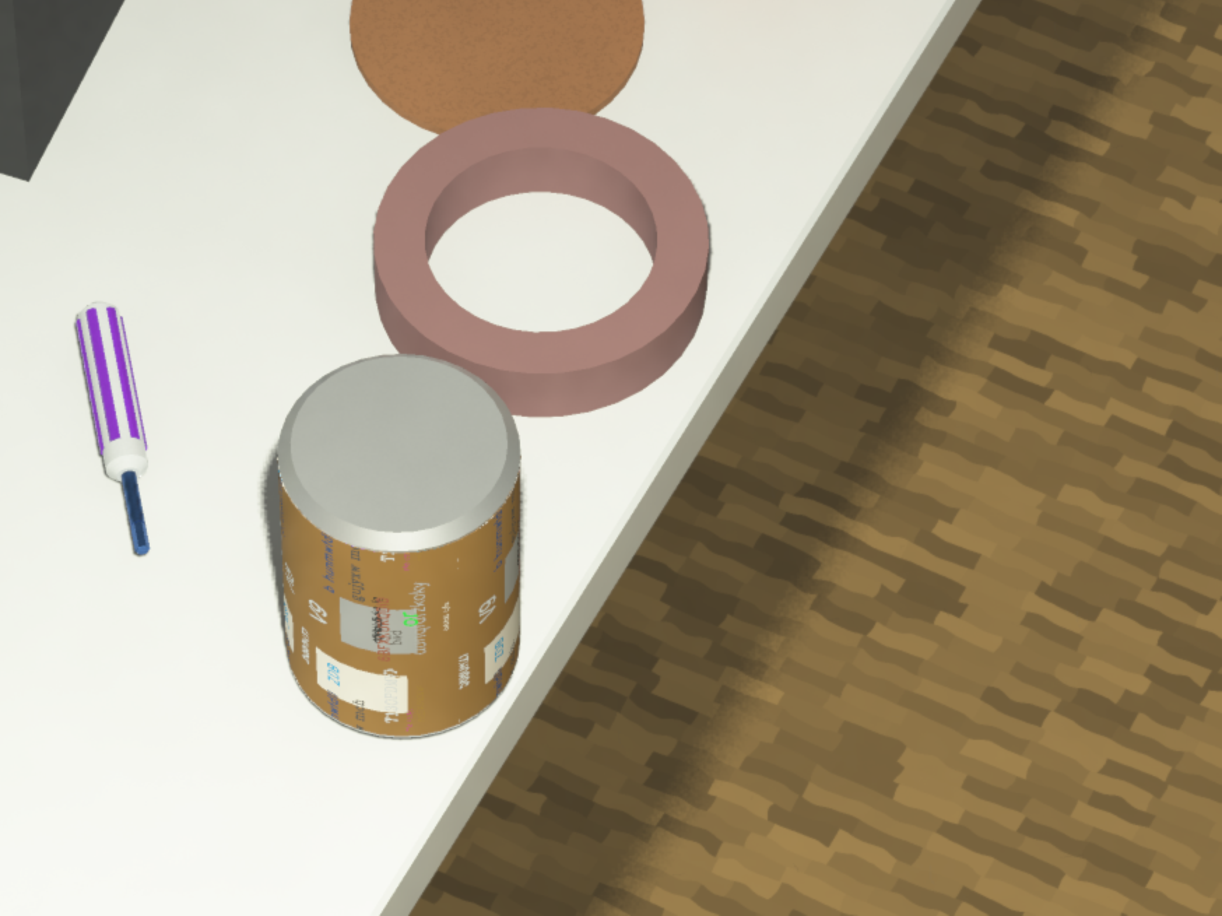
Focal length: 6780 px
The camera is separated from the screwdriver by 219 cm.
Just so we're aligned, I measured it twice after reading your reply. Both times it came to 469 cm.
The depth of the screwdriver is 469 cm.
